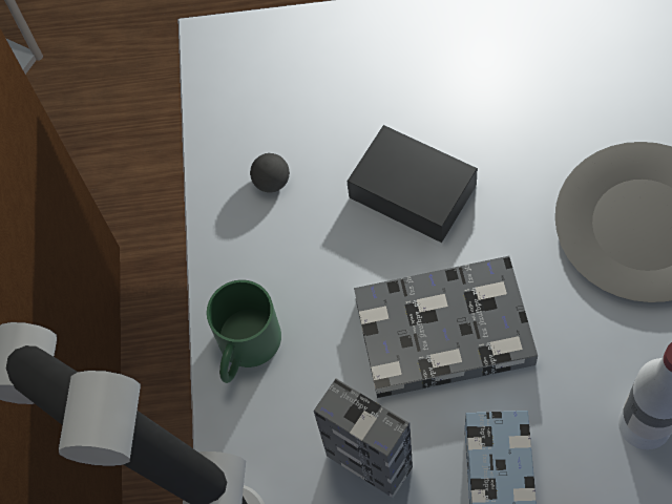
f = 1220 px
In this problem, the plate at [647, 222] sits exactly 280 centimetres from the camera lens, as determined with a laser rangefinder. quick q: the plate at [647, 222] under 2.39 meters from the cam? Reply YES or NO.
NO.
